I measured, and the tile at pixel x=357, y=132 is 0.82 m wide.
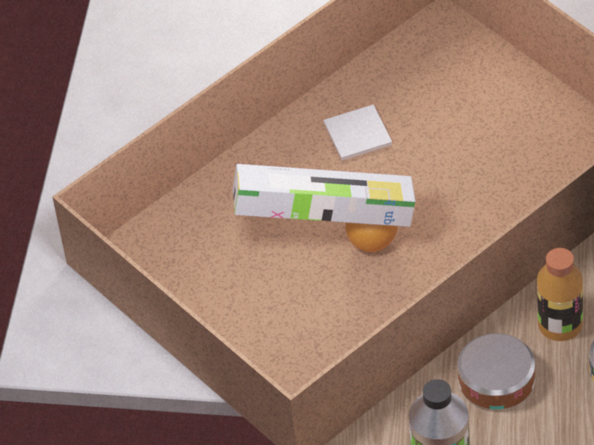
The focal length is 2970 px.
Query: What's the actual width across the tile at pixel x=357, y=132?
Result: About 0.06 m, going by the photo. Is 0.82 m a typo?
